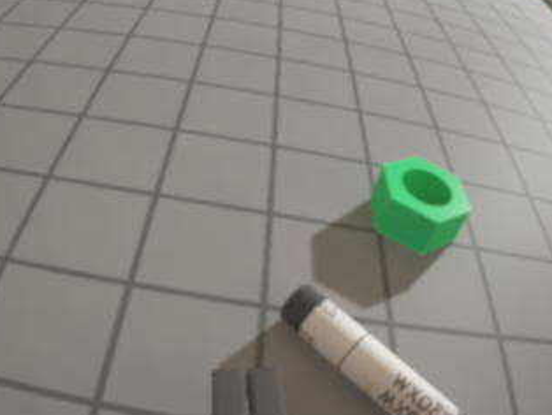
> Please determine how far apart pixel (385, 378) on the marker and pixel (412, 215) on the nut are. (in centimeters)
7.9
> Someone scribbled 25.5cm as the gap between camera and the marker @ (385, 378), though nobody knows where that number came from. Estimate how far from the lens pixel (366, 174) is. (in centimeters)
26.1
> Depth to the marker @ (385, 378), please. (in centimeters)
16.1
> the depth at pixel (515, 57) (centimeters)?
44
